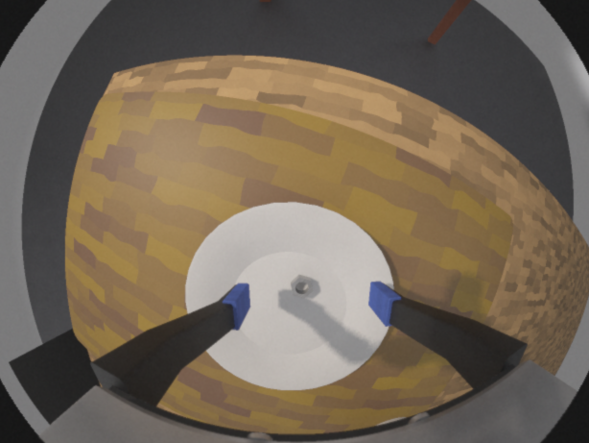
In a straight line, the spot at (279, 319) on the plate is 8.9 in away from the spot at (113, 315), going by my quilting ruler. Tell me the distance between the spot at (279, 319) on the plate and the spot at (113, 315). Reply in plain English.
Straight-line distance, the spot at (279, 319) on the plate to the spot at (113, 315): 8.9 in.
